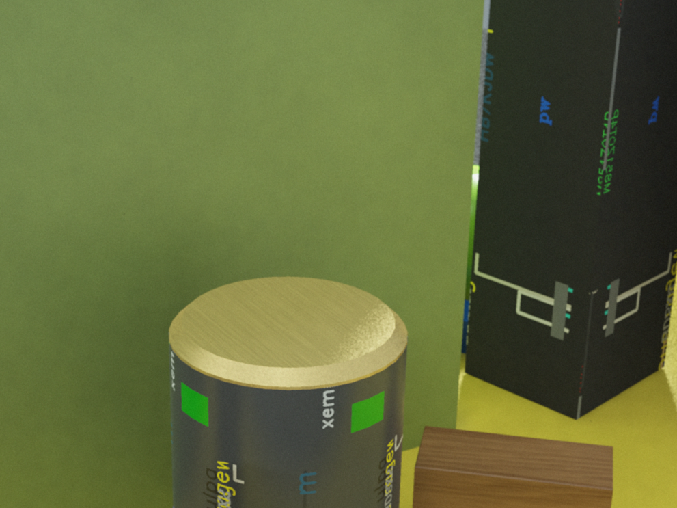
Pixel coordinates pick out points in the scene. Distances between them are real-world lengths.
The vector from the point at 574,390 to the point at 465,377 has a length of 5.9 centimetres.
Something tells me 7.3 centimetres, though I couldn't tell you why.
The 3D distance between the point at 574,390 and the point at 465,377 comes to 5.9 centimetres.
